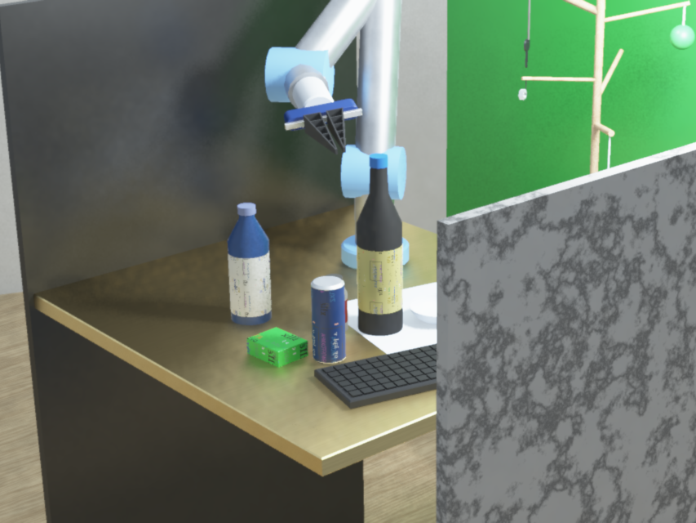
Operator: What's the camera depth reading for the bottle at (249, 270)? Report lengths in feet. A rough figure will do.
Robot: 8 ft.
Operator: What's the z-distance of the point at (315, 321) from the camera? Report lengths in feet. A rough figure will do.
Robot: 8 ft.
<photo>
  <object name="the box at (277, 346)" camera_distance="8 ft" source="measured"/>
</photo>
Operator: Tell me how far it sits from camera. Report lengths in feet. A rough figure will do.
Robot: 8 ft.
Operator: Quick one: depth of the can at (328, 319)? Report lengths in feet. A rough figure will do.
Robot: 8 ft.
